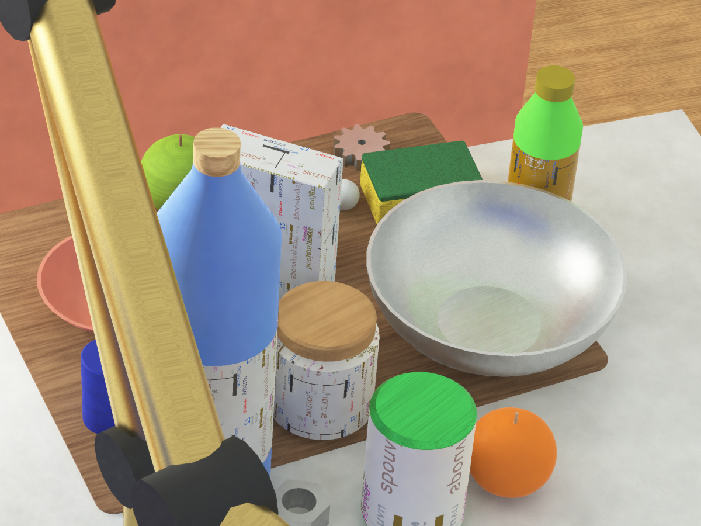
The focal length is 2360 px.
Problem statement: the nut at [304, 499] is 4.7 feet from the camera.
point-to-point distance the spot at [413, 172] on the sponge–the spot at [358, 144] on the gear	0.2 feet
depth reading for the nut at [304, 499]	4.7 feet
